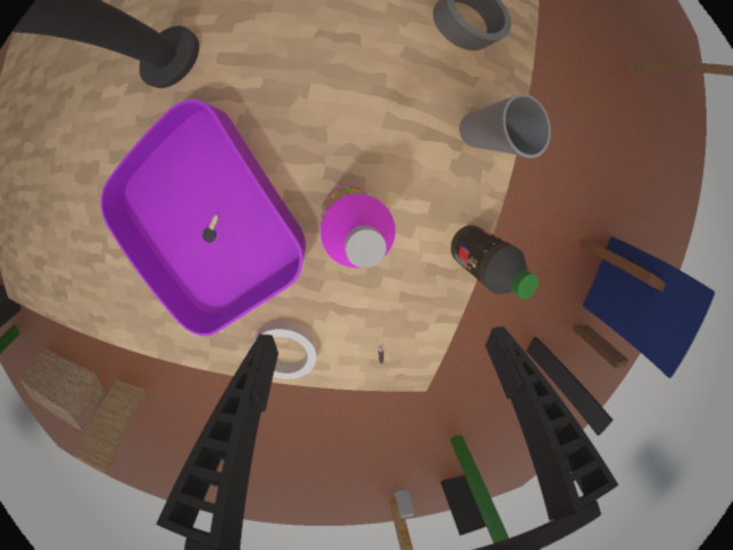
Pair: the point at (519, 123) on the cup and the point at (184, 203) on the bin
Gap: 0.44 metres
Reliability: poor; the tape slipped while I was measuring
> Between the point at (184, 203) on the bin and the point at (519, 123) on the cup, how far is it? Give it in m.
0.434
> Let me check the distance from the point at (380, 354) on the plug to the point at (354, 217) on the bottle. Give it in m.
0.282
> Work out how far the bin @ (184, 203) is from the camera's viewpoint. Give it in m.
0.289
